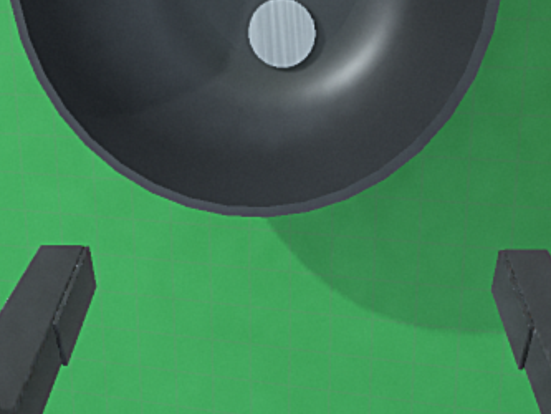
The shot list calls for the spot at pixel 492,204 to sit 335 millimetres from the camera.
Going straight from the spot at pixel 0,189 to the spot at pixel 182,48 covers 97 millimetres.
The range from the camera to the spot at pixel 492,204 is 224 millimetres.
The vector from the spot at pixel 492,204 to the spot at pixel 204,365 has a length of 123 millimetres.
